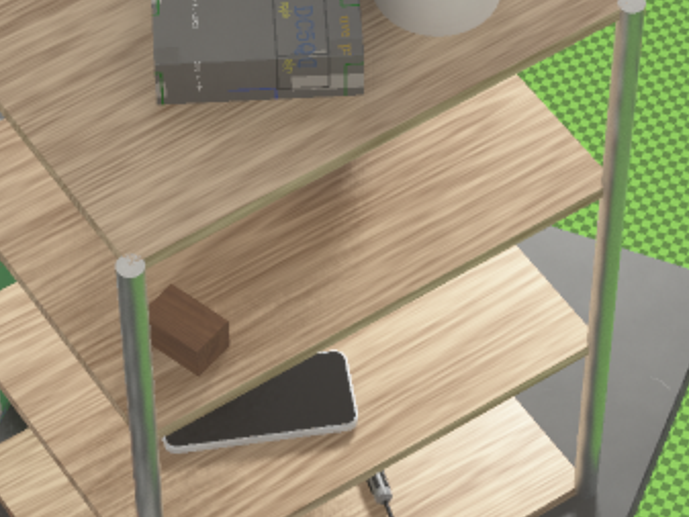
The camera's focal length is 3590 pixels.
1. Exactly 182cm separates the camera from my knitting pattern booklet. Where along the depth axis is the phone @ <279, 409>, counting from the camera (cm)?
269cm
